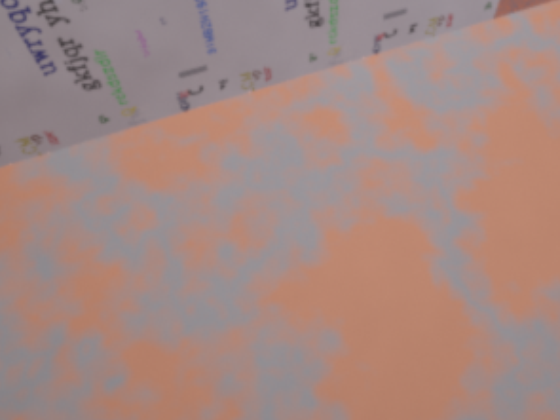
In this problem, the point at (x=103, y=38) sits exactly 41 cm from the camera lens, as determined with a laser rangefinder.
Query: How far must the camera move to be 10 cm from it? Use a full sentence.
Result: That would be 31 cm.
